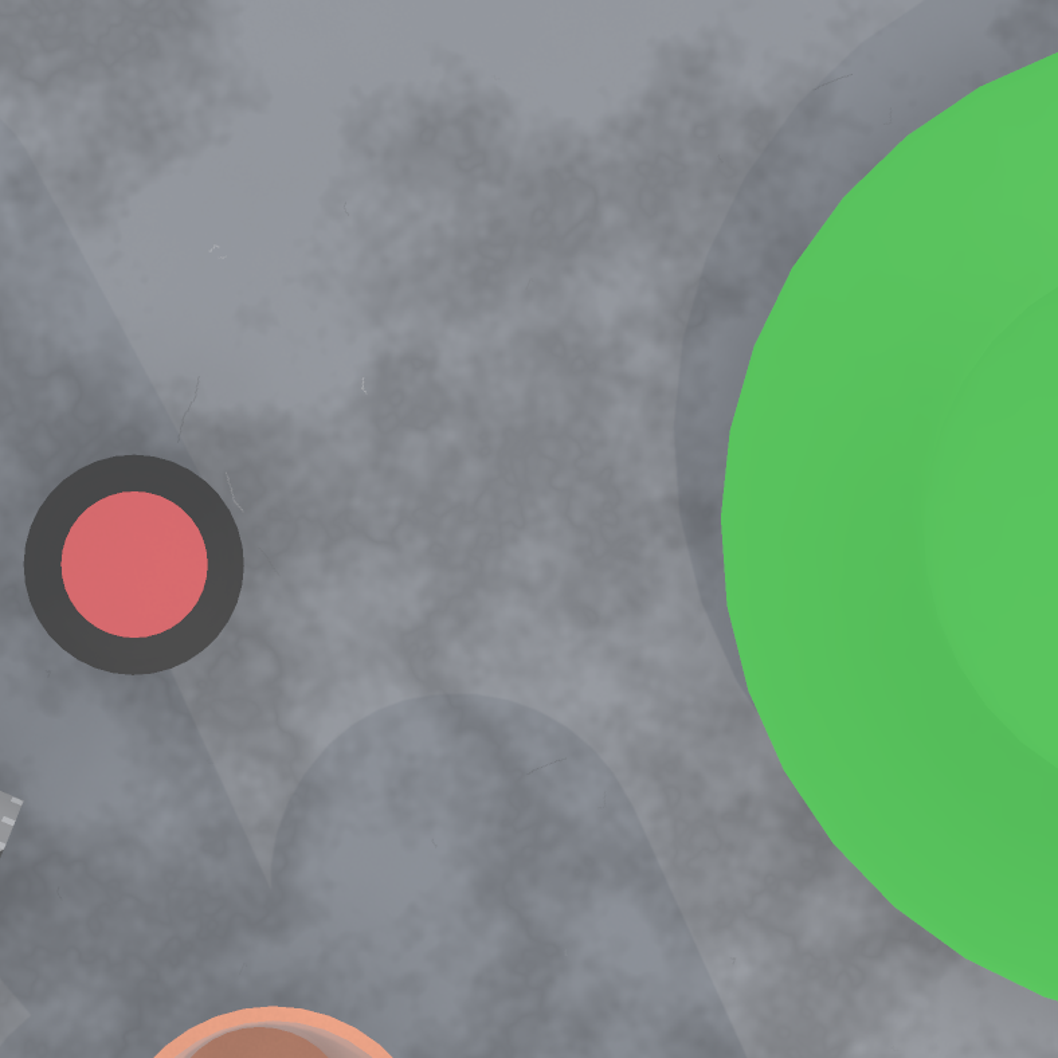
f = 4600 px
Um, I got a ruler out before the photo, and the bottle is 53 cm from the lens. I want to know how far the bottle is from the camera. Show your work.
Distance ≈ 53.0 cm (as stated)
There's nothing to calculate: the depth is 53.0 cm.
